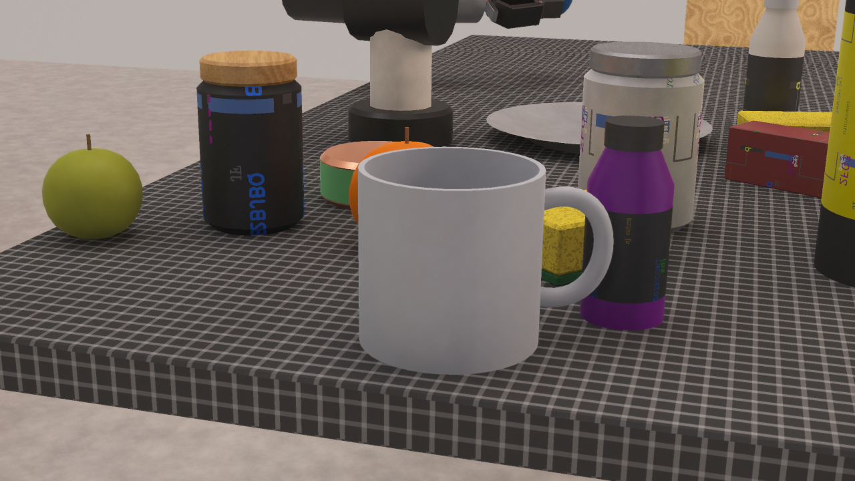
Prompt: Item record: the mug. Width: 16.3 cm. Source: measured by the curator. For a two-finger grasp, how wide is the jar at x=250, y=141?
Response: 8.6 cm wide.

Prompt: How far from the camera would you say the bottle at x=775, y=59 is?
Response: That's 127.5 cm.

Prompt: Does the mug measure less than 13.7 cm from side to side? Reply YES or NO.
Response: NO.

